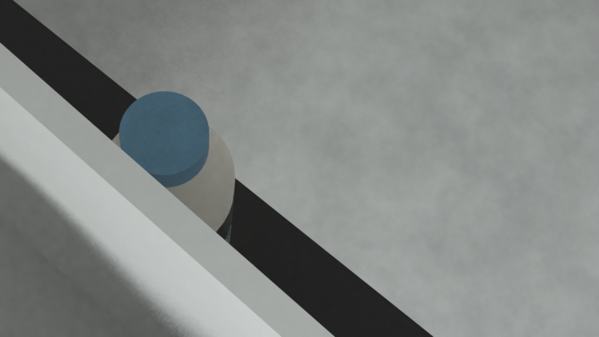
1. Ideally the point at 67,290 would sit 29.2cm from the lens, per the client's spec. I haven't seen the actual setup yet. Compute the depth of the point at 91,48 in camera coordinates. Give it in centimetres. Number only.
138.9
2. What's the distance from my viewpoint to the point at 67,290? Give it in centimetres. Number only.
53.6
